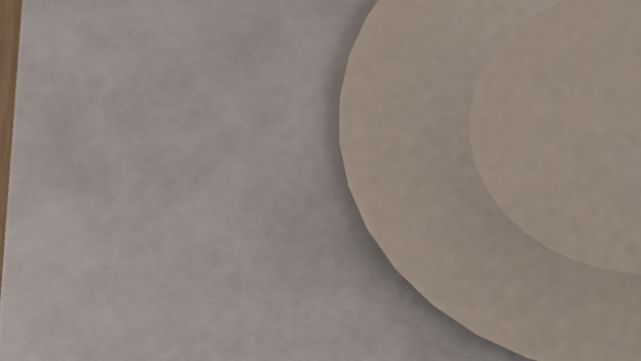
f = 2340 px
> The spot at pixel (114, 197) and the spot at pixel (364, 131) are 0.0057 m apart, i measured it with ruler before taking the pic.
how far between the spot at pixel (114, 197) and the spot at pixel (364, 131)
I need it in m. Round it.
Roughly 0.11 m. The 0.0057 m figure must have the wrong number or unit.
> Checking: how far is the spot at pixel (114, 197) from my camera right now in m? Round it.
1.03 m.
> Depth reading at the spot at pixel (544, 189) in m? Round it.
1.01 m.
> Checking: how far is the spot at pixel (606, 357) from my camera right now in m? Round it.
0.95 m.
